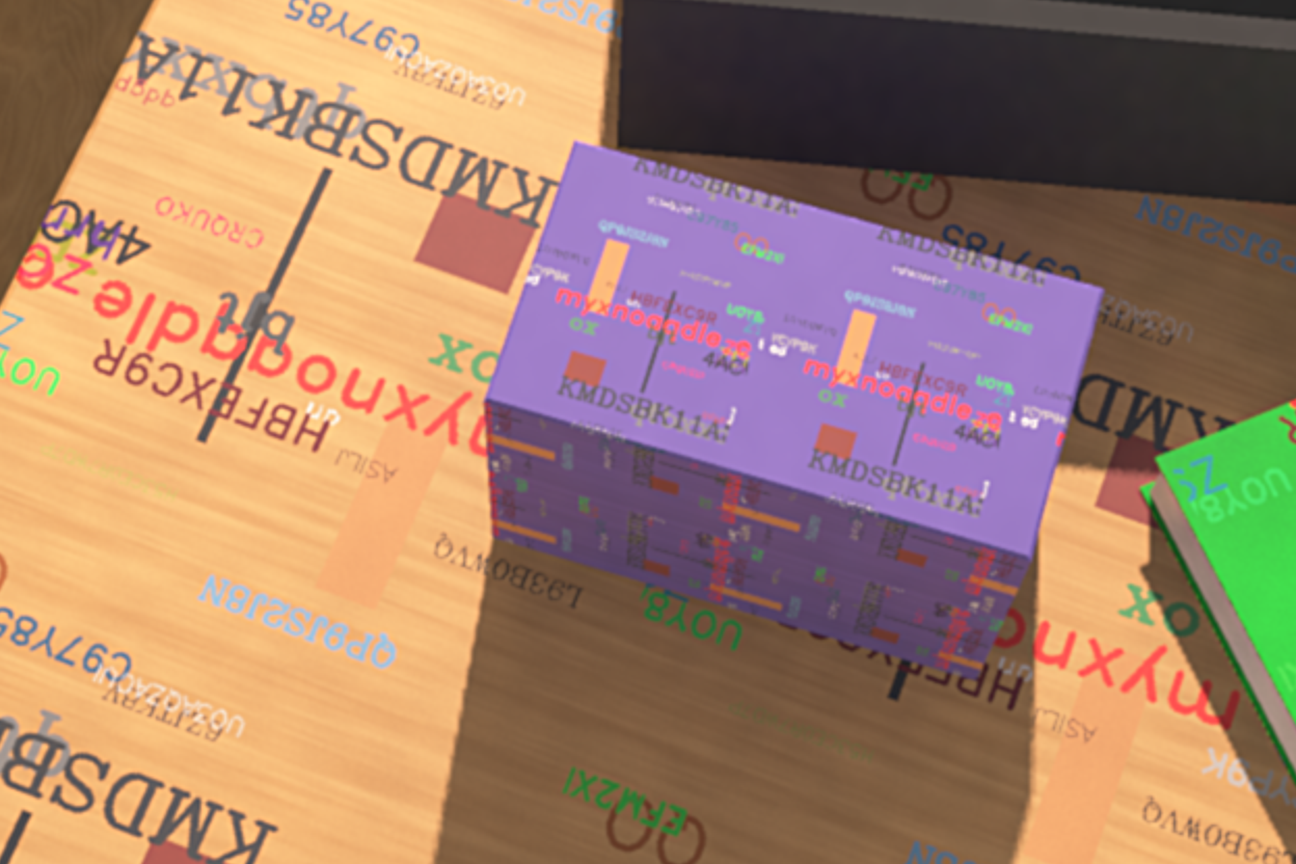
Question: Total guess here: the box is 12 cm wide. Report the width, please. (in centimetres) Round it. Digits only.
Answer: 11

